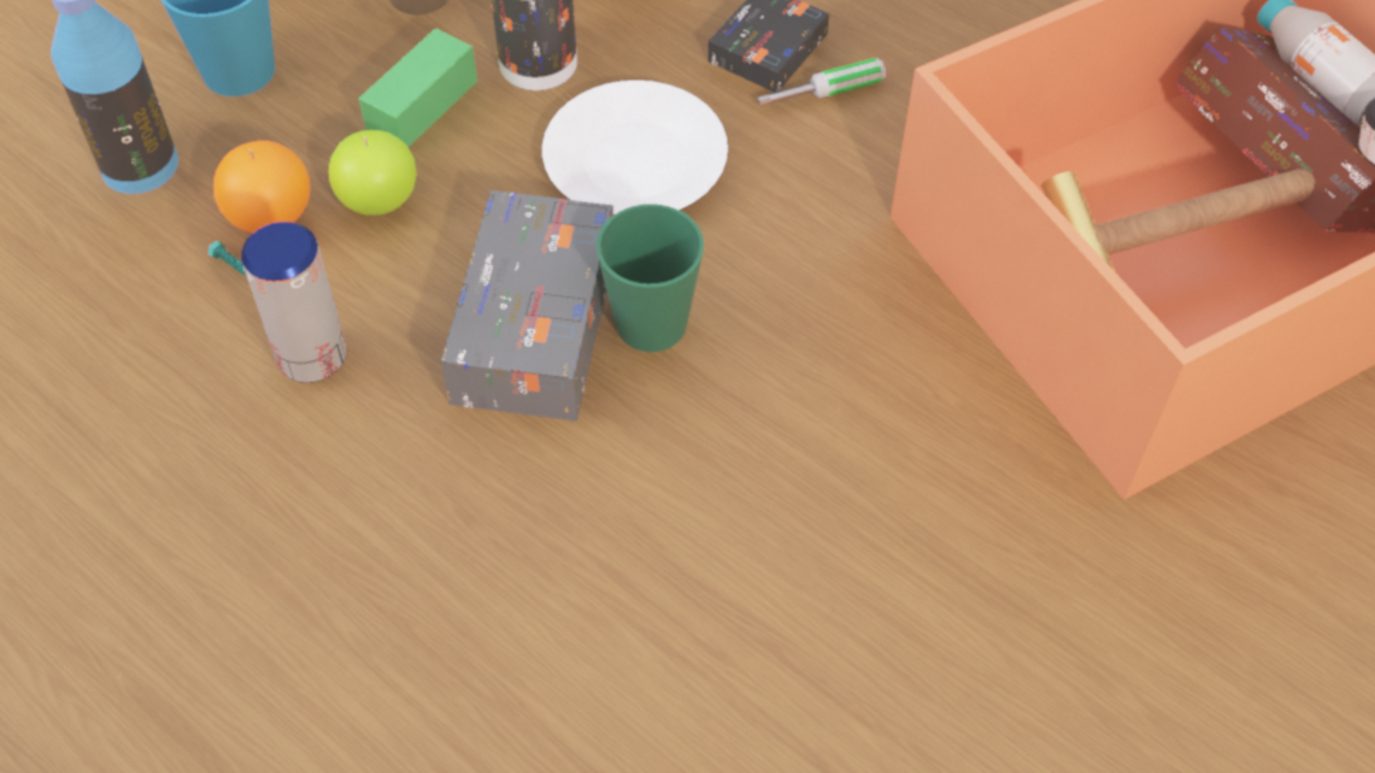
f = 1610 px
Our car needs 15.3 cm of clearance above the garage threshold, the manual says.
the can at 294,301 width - 5 cm
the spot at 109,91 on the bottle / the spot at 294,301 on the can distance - 25.4 cm
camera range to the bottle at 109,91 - 123.6 cm
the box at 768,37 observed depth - 140.2 cm
